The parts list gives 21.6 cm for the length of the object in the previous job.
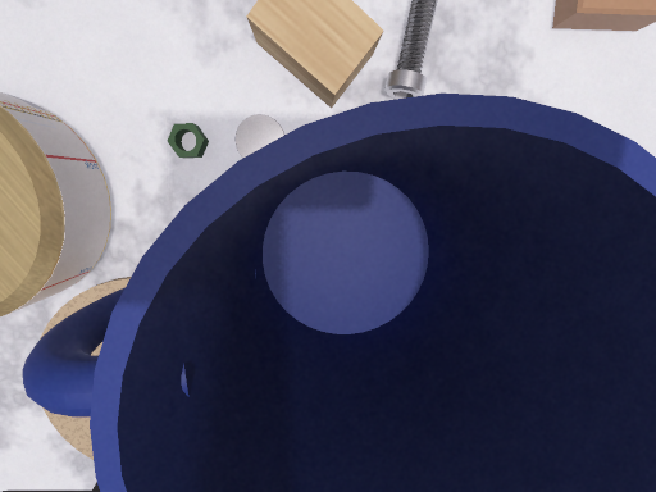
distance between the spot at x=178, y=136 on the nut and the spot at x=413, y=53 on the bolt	9.8 cm
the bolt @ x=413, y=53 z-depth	12.1 cm
